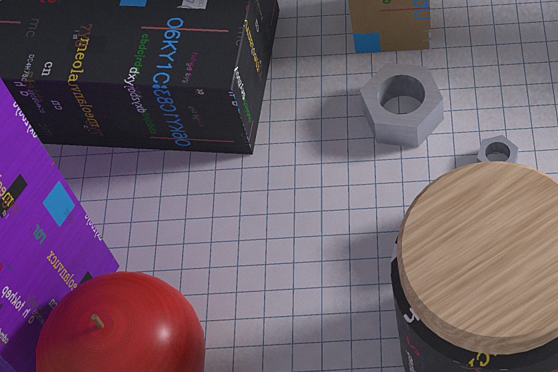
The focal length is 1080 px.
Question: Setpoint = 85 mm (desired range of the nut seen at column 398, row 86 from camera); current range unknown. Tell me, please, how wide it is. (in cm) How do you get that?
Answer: Distance from the camera ~ 56.4 cm
Edge pixels: (361, 101), (442, 108)
Size in the image = sqrt((442 - 361)**2 + (108 - 101)**2) = 81 px
True size = distance from the camera * size in the image / focal length = 56.4 * 81 / 1080 = 4.2 cm
